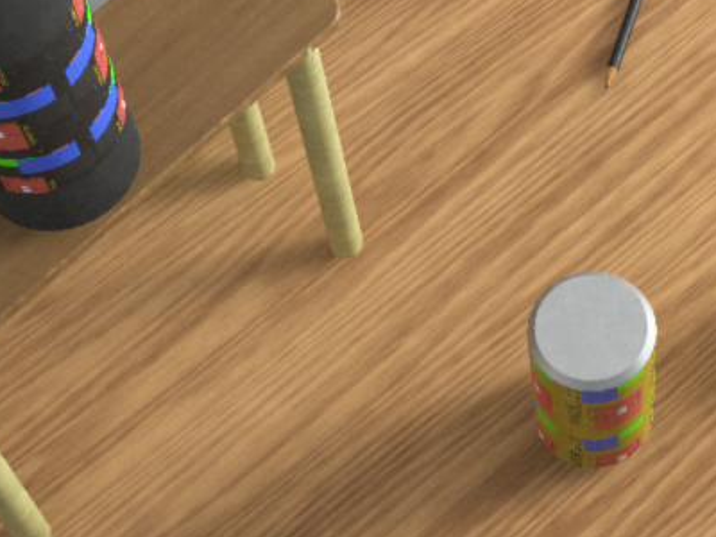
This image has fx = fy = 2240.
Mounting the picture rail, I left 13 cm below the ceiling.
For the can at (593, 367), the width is 6 cm.
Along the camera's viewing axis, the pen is 138 cm out.
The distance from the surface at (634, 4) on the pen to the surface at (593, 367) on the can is 31 cm.
